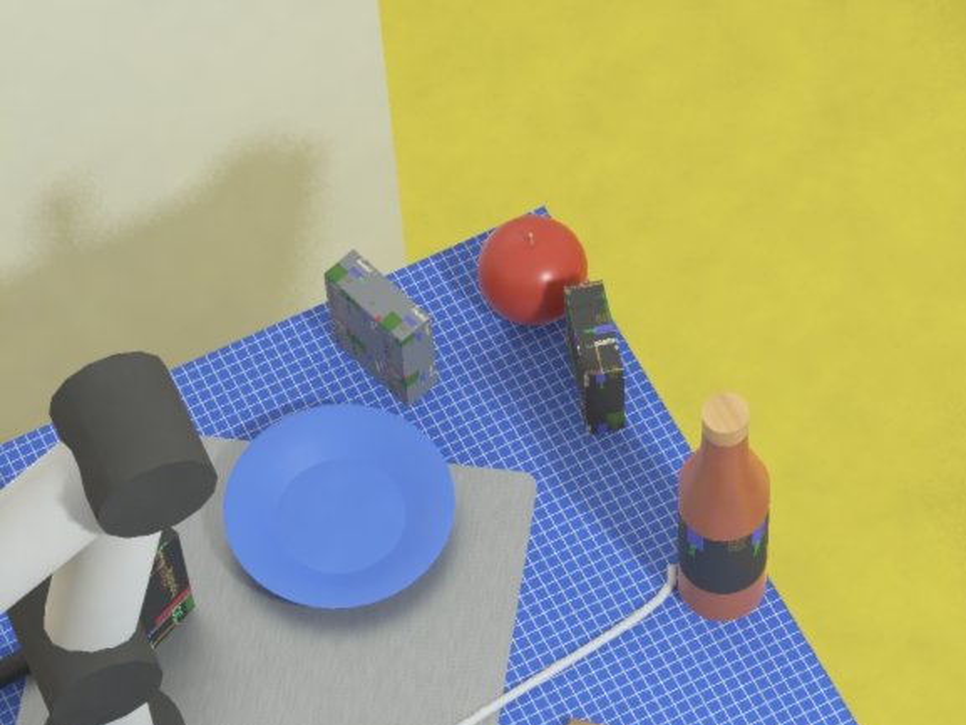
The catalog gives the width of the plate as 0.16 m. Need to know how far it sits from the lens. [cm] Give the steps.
True size ≈ 16.0 cm (as stated)
Opposite edges: (223, 505), (454, 505)
Size in the image = 454 - 223 = 231 px
Focal length ≈ 4020 px
Depth = focal length · true size / size in the image = 4020 · 16.0 / 231 = 278.4 cm
